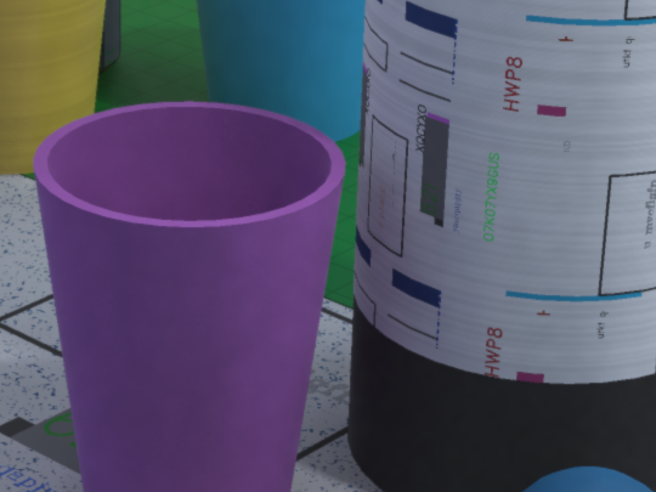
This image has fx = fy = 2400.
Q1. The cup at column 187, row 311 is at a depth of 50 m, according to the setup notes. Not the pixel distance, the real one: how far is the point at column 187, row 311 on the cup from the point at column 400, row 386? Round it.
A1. 7 centimetres

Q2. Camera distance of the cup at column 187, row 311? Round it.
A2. I think there's been a mix-up: it looks like 50 centimetres, not 50 m.

